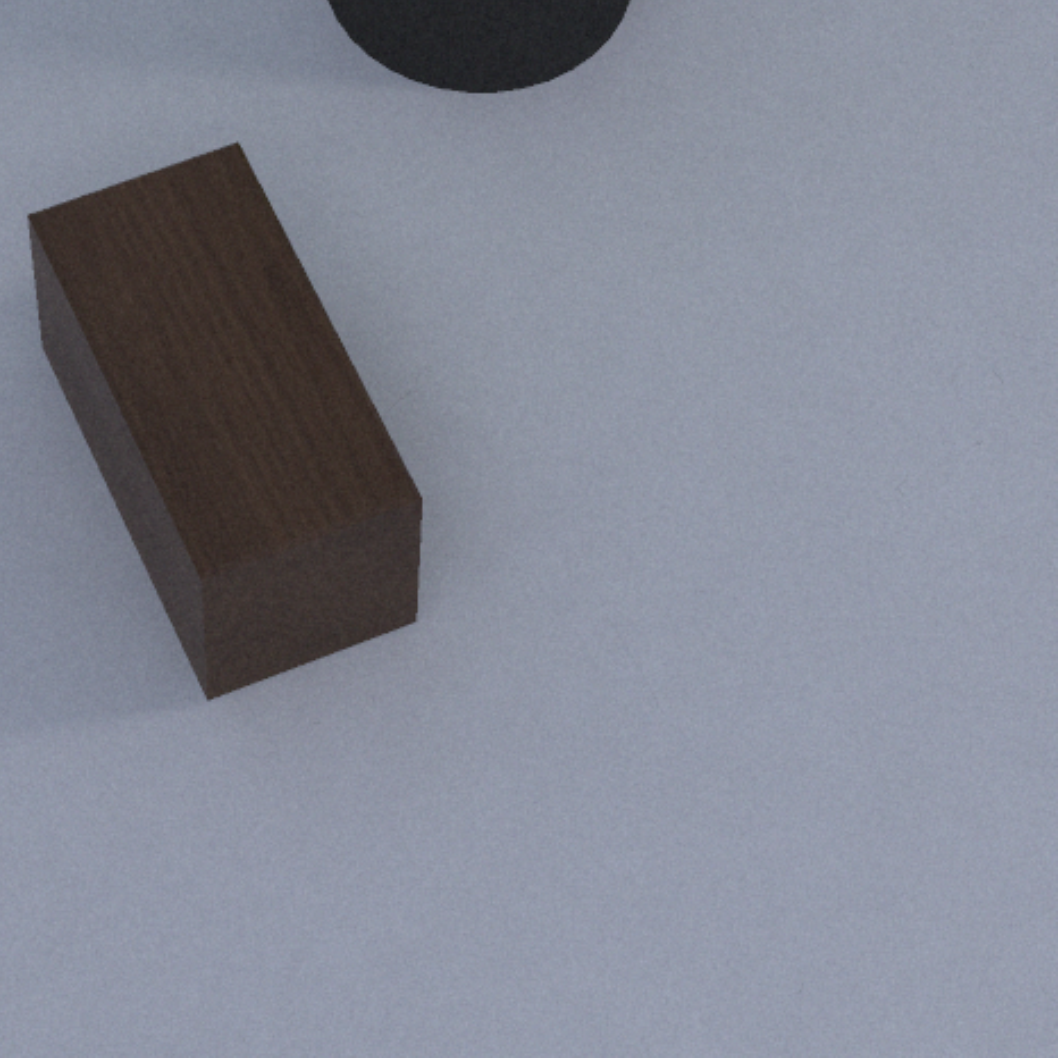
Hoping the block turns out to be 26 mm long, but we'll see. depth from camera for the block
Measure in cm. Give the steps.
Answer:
Physical size: about 11.2 cm
Endpoints: (120, 183), (338, 650)
Size in pixels = sqrt((338 - 120)^2 + (650 - 183)^2) = 515 px
Focal length: about 3810 px
Distance from the camera = focal length * physical size / size in pixels = 3810 * 11.2 / 515 = 82.9 cm
